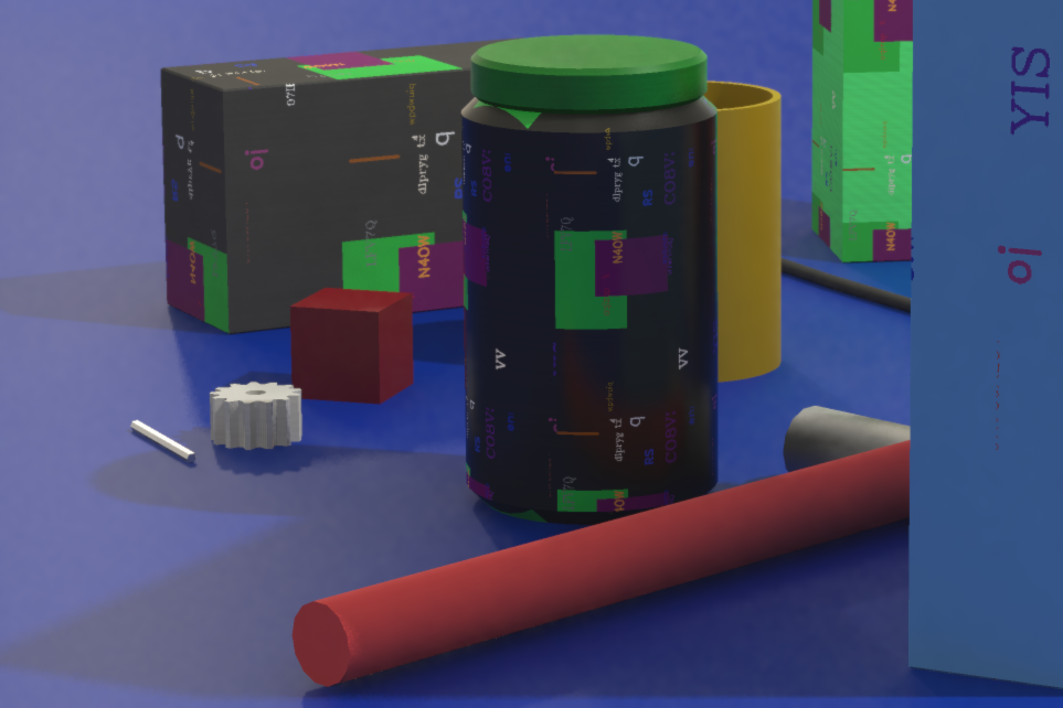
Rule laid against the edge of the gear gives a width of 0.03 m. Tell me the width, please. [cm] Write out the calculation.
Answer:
True size = 3.0 cm, as given
No estimate is needed, so the answer is 3.0 cm.
